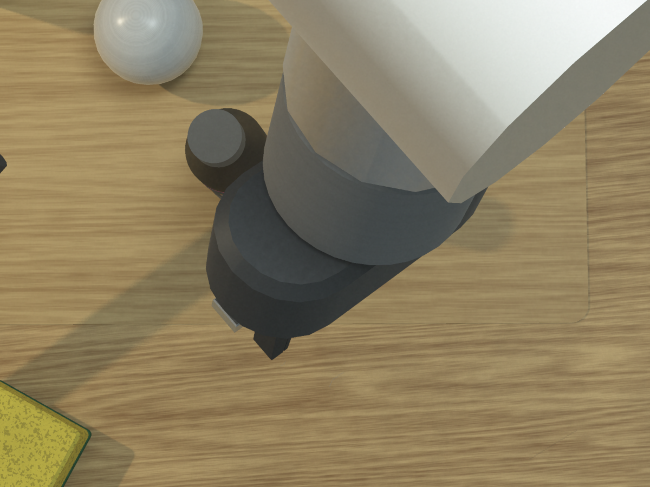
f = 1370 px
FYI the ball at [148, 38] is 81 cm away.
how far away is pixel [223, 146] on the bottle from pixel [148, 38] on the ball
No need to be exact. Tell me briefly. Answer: I get 11 cm.
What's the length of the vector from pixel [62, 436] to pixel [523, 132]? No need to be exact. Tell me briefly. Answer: It comes to 54 cm.
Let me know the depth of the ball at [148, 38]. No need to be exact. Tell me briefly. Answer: That's 81 cm.
